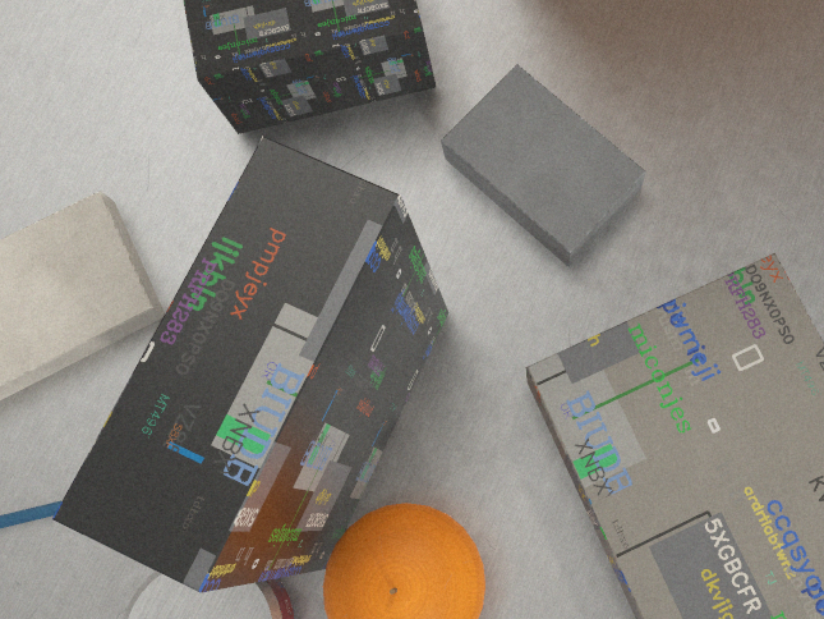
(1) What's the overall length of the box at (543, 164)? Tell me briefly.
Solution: 4.1 inches, roughly.
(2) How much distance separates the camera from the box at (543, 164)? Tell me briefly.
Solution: Roughly 23.2 inches.
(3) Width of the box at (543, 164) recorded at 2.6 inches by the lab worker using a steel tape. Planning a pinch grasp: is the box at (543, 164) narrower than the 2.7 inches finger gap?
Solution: yes
